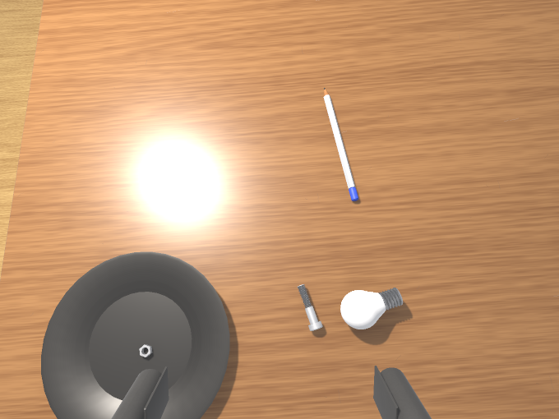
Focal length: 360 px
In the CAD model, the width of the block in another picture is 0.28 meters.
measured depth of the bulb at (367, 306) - 0.31 meters
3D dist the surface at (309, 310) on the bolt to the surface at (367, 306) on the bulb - 0.05 meters
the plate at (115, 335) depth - 0.33 meters
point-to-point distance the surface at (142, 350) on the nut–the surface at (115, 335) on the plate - 0.03 meters
